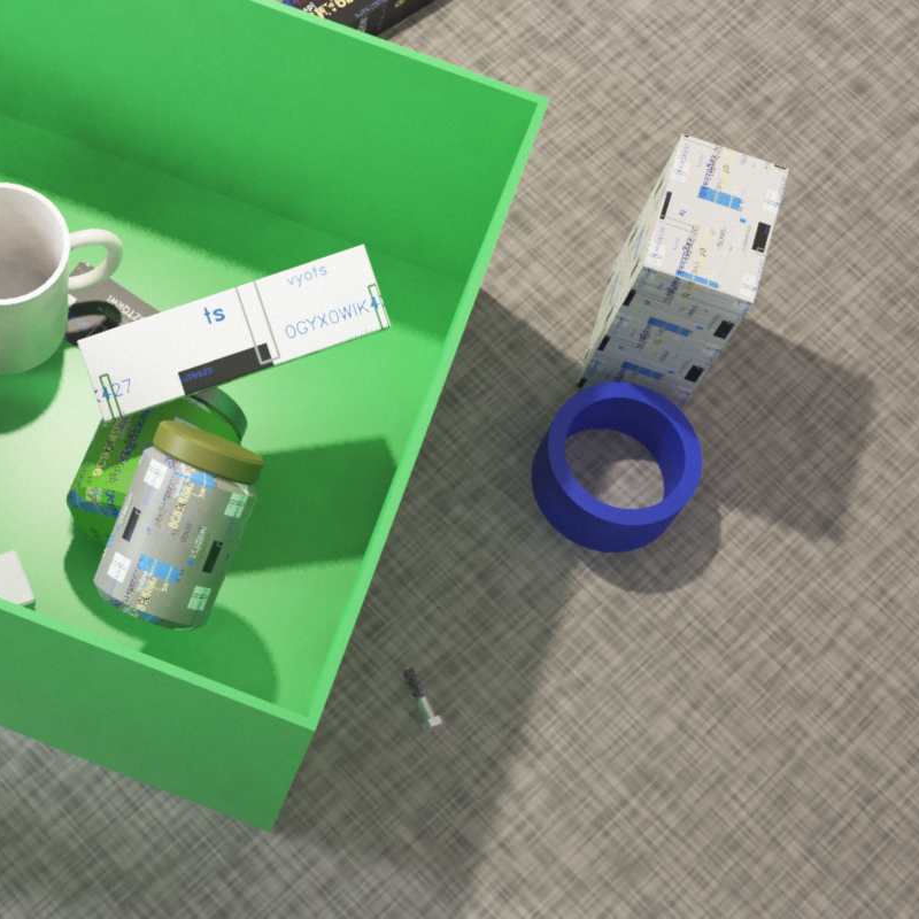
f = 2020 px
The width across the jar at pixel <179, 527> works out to 0.067 metres.
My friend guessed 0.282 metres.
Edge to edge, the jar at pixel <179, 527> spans 0.067 metres.
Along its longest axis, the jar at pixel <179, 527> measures 0.109 metres.
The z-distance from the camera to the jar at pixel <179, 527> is 1.112 metres.
